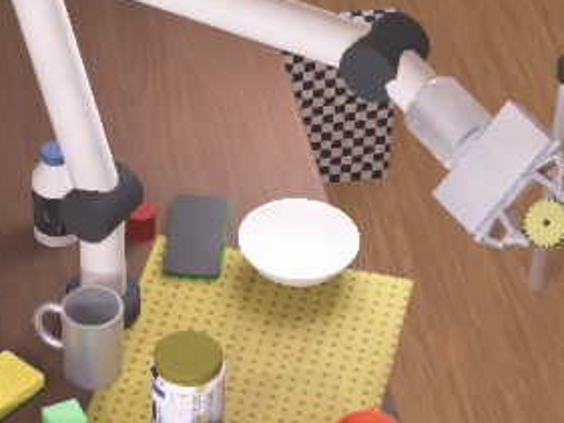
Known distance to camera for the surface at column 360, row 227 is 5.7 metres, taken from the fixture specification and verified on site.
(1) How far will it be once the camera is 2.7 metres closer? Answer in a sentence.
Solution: It works out to 3 metres.
